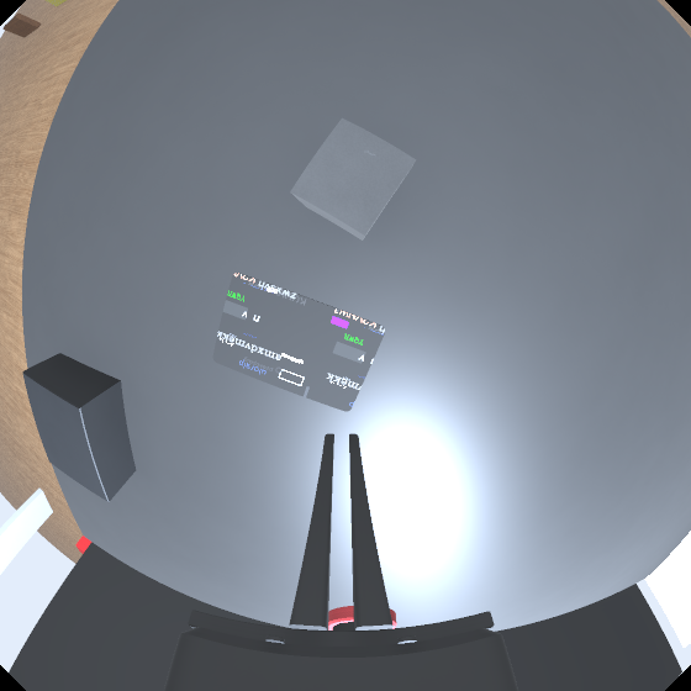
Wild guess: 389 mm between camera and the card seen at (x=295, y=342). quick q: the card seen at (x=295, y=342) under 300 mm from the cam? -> yes
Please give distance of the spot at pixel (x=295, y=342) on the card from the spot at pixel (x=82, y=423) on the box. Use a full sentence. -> The 3D distance between the spot at pixel (x=295, y=342) on the card and the spot at pixel (x=82, y=423) on the box comes to 153 mm.
